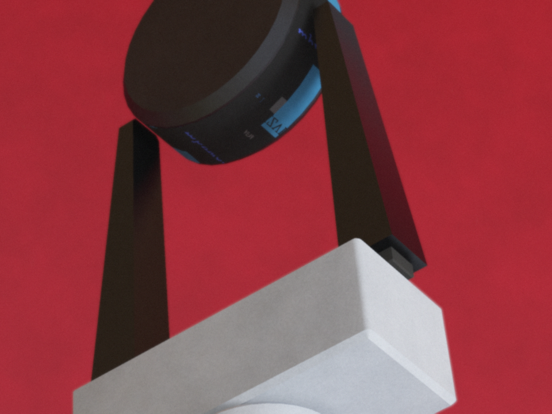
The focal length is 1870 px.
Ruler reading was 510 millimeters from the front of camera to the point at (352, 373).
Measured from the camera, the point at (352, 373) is 510 millimeters away.
